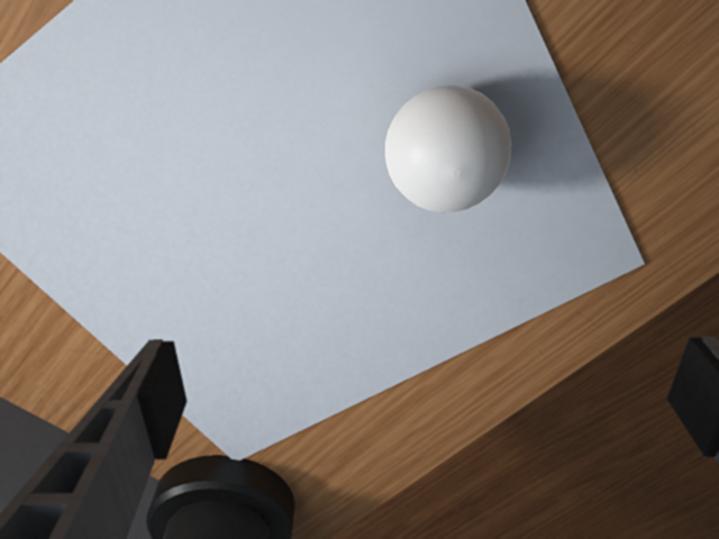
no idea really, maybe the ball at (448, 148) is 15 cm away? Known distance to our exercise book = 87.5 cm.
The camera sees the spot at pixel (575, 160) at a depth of 25.1 cm.
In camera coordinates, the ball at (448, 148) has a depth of 19.9 cm.
